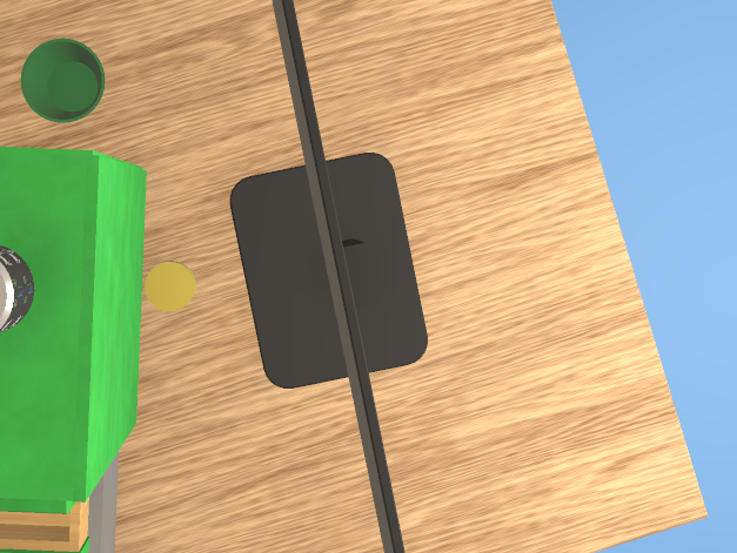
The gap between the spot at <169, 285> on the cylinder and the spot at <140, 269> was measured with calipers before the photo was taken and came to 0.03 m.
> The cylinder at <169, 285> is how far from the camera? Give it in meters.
1.71 m
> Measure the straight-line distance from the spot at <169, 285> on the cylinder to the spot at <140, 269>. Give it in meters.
0.03 m
